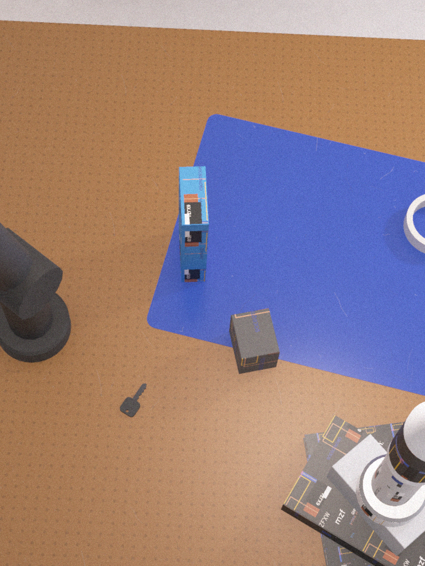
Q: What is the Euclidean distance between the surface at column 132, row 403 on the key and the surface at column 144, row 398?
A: About 0.019 m.
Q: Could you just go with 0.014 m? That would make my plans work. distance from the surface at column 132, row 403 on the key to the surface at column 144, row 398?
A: About 0.019 m.
